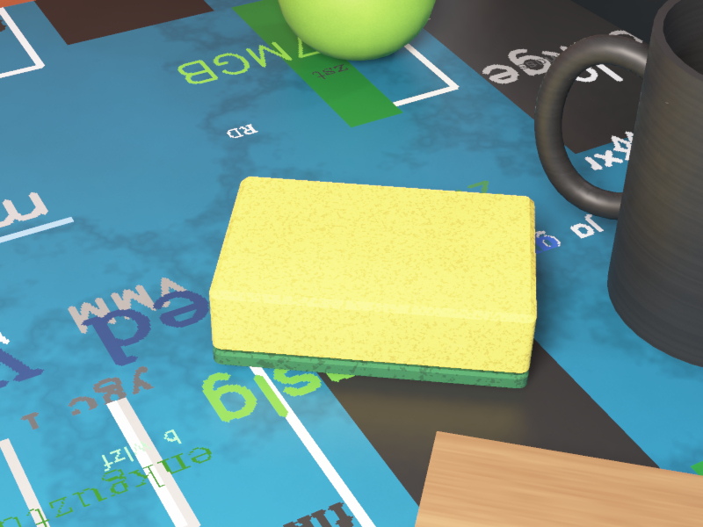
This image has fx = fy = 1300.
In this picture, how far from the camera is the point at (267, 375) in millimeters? Looks like 433 millimetres.
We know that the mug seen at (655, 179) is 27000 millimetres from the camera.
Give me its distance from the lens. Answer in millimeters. That 27000 millimetres doesn't fit this picture. I'd estimate 417 millimetres.
